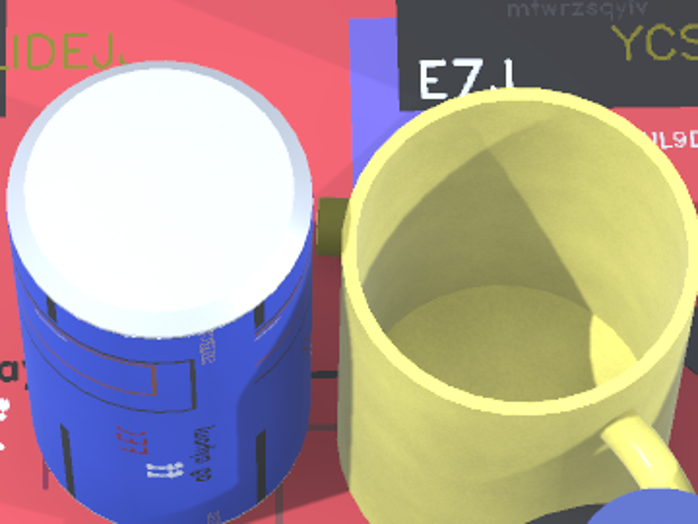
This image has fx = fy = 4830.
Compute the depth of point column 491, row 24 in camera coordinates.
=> approx. 1194 millimetres
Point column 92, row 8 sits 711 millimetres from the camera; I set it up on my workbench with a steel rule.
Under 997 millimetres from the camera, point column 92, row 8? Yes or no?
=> yes
